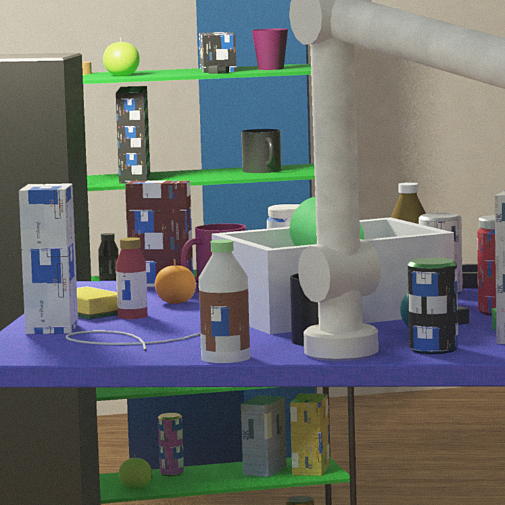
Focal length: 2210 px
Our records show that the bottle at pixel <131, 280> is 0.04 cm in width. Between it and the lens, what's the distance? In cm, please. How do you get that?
0.04 cm can't be right, so I'll go by the picture.
True span ≈ 4.4 cm
Endpoints: (116, 278), (146, 277)
Apparent span = √((146 - 116)² + (278 - 277)²) = 30 px
Depth = focal length × true span / apparent span = 2210 × 4.4 / 30 = 324.1 cm
